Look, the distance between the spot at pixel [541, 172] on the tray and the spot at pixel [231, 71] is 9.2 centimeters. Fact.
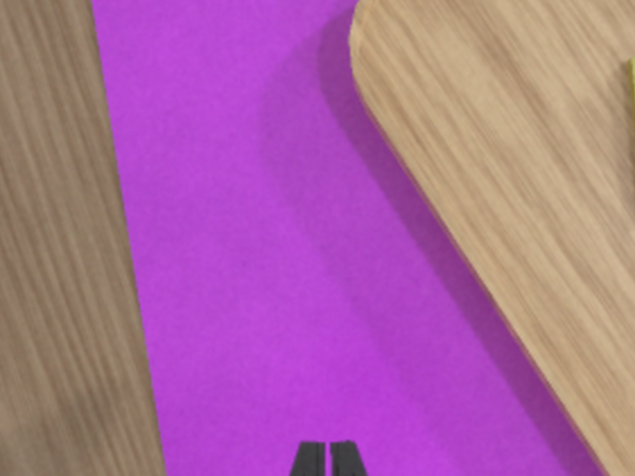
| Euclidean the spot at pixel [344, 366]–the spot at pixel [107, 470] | 7.6 centimeters |
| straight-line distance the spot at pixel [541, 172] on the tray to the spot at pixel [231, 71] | 9.2 centimeters |
